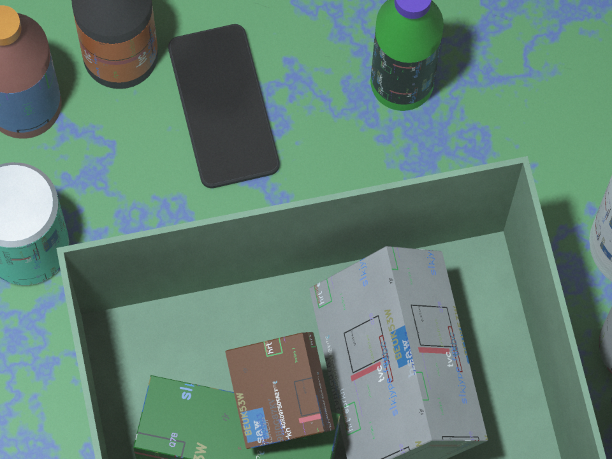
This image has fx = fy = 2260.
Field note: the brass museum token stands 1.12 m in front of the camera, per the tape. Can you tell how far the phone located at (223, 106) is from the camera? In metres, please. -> 1.99 m.
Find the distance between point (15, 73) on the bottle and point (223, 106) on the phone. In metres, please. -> 0.21 m.
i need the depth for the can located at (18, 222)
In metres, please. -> 1.84 m.
